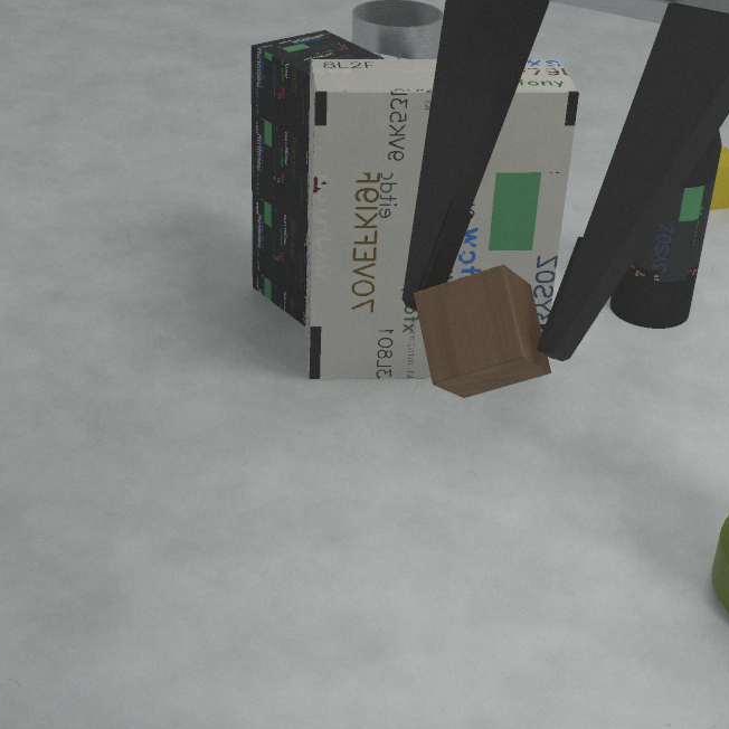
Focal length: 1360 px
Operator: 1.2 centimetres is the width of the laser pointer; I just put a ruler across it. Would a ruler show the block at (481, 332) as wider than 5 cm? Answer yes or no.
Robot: No
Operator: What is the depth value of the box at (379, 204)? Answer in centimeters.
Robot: 88 cm
